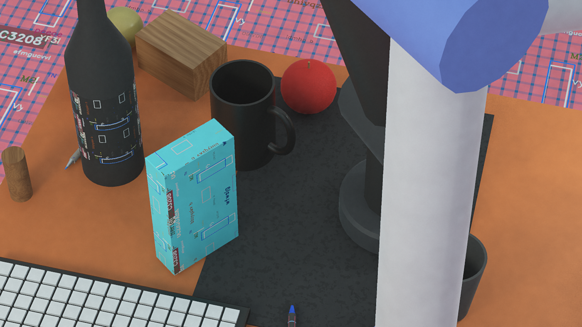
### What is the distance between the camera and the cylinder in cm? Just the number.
163

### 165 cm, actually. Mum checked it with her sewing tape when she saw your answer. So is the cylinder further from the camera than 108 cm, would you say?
yes

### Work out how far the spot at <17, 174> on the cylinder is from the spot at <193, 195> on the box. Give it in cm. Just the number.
24

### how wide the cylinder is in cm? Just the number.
3

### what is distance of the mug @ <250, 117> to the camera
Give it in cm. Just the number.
165

